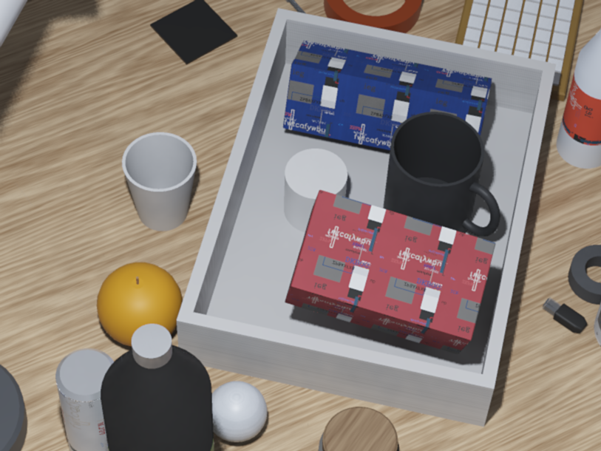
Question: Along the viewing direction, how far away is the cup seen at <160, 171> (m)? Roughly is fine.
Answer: roughly 1.7 m

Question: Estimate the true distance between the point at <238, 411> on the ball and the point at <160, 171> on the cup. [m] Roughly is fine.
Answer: roughly 0.3 m

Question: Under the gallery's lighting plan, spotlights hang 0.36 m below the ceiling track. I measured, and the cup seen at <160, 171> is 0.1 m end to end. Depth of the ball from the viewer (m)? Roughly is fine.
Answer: roughly 1.5 m

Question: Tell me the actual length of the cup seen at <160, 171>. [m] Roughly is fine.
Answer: 0.1 m

